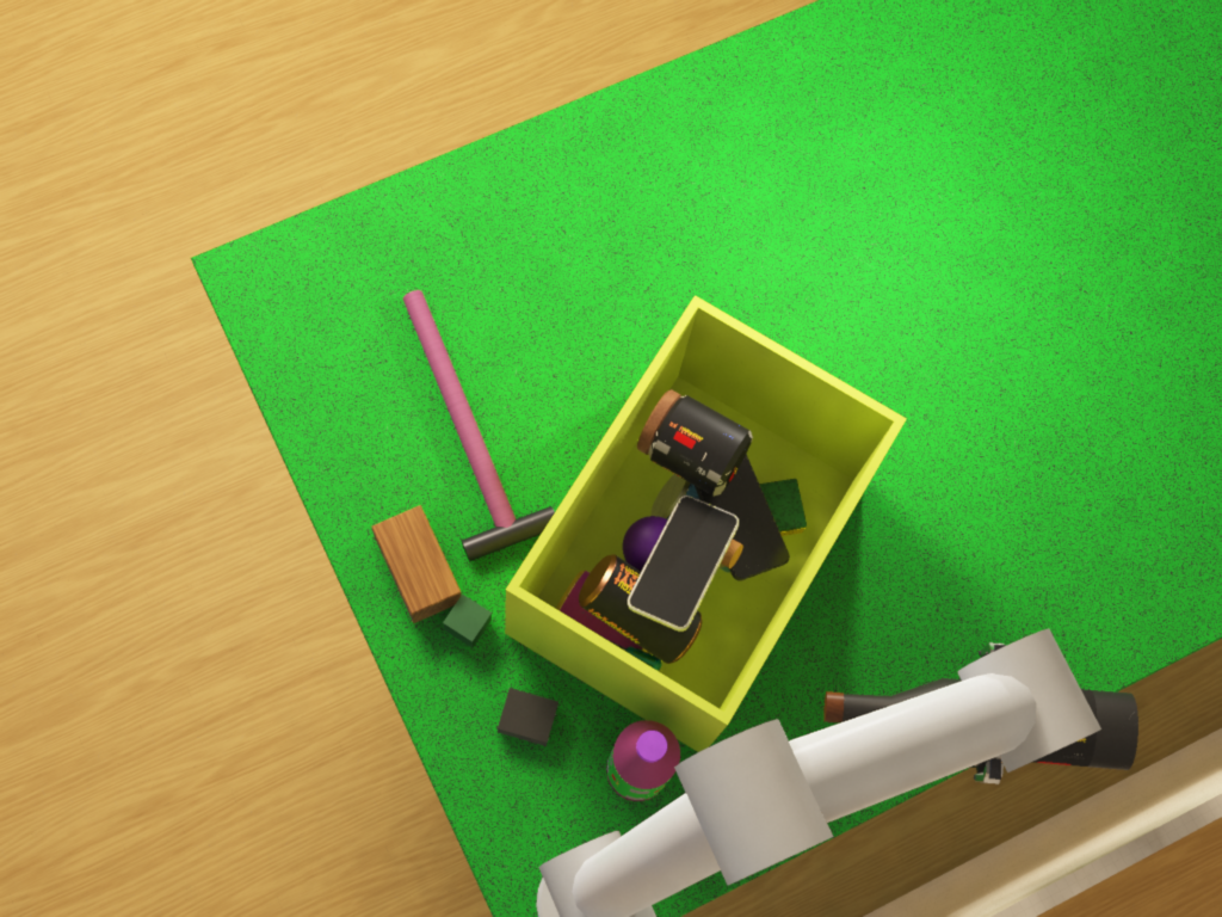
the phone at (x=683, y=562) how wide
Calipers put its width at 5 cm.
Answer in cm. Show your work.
Physical size = 5.0 cm (your figure)
Answer: 5.0 cm
